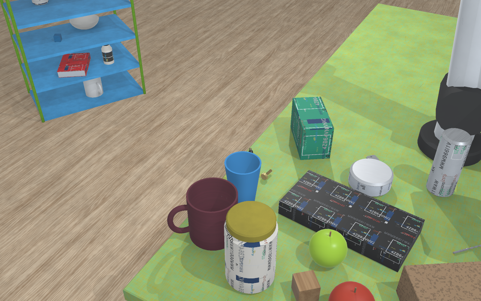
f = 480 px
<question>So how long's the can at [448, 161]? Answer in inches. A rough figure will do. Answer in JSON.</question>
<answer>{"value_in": 5}</answer>
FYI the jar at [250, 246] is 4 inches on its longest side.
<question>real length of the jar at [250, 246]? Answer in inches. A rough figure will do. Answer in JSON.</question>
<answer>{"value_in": 4}</answer>
